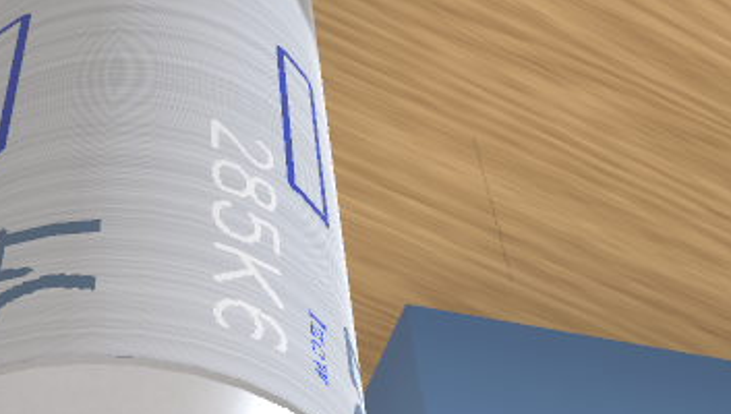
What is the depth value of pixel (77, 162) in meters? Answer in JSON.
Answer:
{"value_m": 0.13}
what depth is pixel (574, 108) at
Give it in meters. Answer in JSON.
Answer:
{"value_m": 0.26}
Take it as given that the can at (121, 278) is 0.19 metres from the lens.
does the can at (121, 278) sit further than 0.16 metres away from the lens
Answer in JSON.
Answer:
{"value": true}
